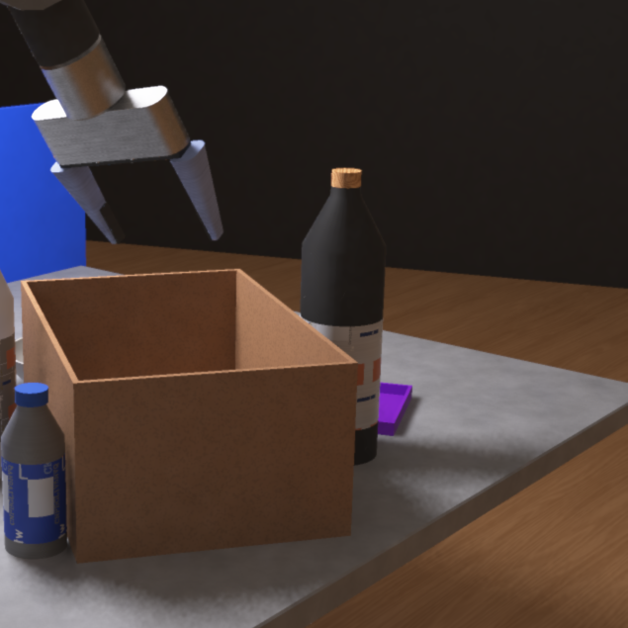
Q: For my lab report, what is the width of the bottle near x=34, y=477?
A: I'd put it at 5.5 centimetres.
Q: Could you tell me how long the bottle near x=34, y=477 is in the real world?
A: around 15.9 centimetres
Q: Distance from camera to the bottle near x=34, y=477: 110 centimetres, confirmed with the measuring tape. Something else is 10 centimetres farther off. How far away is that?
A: That comes to 120 centimetres.
